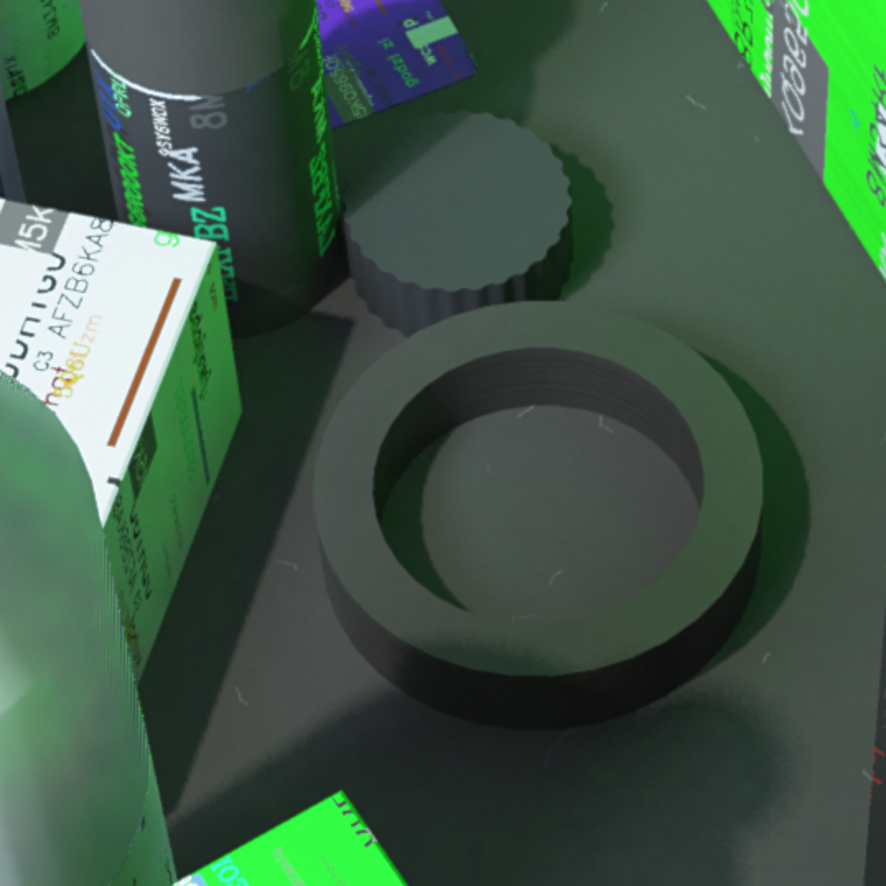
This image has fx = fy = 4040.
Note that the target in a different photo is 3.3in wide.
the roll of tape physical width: 4in
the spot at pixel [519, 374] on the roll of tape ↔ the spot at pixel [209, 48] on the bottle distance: 4.6in
